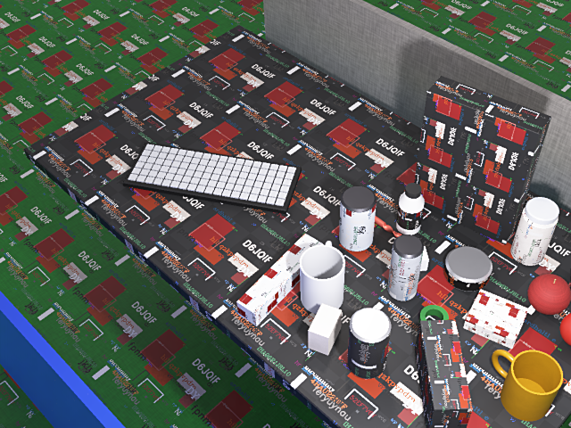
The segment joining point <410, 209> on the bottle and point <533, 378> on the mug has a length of 37.3cm.
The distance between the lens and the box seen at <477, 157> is 130.1cm.
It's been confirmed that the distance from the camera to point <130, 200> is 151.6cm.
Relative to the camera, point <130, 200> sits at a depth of 151.6cm.
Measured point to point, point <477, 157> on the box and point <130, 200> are 70.6cm apart.
